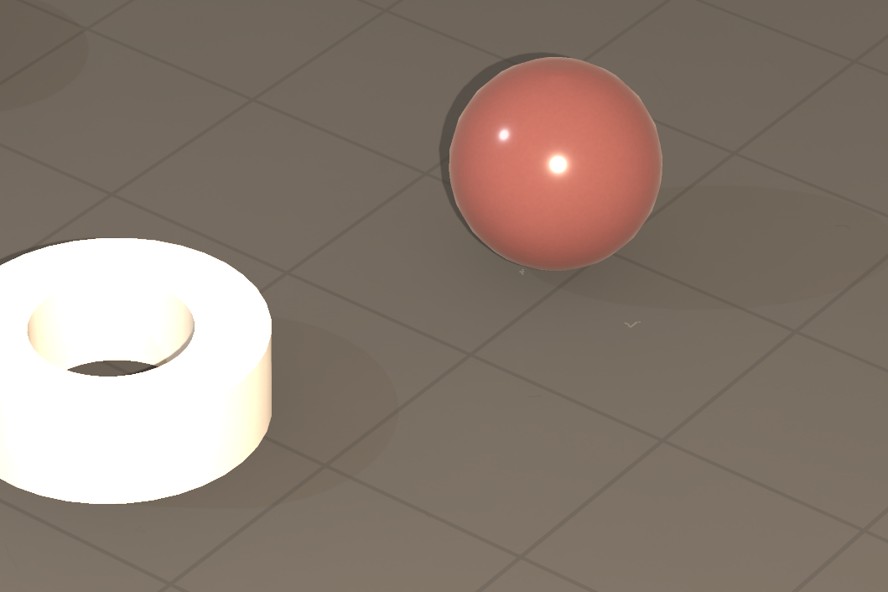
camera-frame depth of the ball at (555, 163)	37.7 in
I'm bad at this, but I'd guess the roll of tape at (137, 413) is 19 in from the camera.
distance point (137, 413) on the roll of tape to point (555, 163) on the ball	4.1 in
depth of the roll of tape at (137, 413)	35.8 in
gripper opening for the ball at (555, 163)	1.7 in
